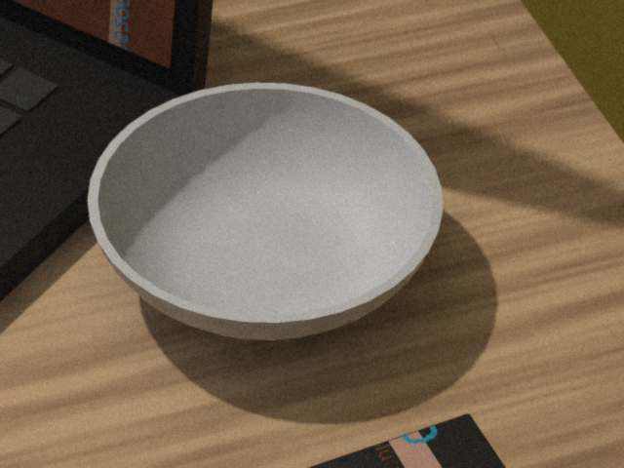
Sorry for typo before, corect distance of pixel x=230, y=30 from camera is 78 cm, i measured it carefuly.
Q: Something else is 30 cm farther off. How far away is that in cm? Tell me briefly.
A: That would be 108 cm.
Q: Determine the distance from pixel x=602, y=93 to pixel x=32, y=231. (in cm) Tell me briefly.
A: Measured in 3D, the distance from pixel x=602, y=93 to pixel x=32, y=231 is 23 cm.
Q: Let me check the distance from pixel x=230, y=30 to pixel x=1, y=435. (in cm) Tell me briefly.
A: The direct distance between pixel x=230, y=30 and pixel x=1, y=435 works out to 22.8 cm.
